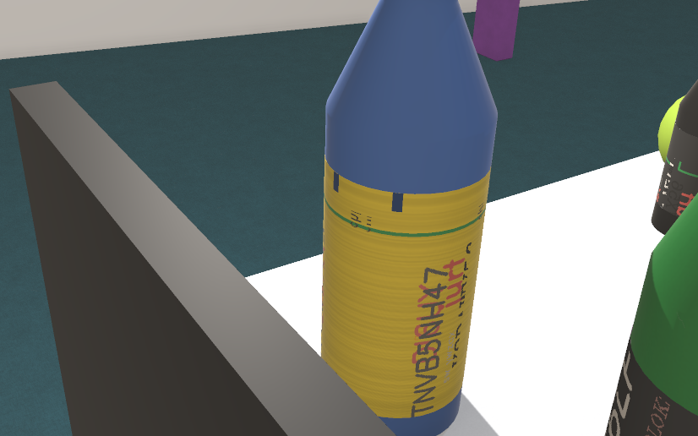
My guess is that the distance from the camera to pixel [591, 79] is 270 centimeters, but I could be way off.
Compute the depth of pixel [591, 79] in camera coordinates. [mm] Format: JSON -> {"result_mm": 3430}
